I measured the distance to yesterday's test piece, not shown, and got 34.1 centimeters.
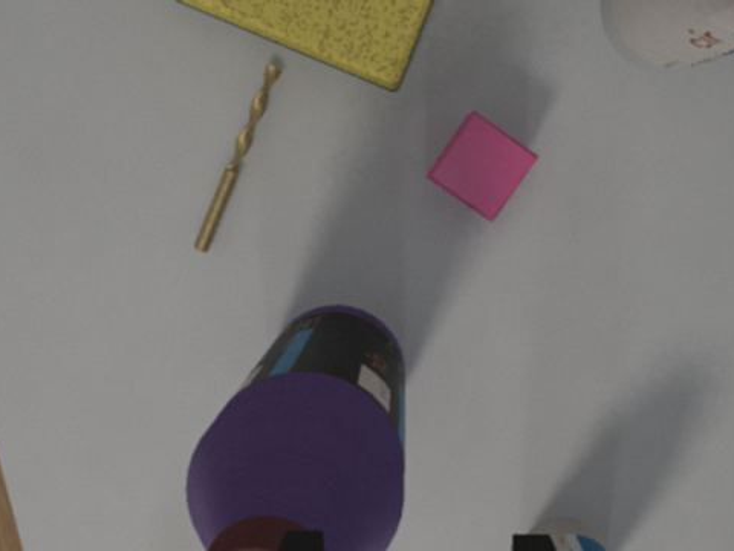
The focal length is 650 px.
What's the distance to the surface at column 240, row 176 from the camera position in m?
0.293

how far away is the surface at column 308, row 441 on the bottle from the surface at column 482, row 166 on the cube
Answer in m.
0.135

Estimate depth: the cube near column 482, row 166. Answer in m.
0.255

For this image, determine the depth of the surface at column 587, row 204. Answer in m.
0.286

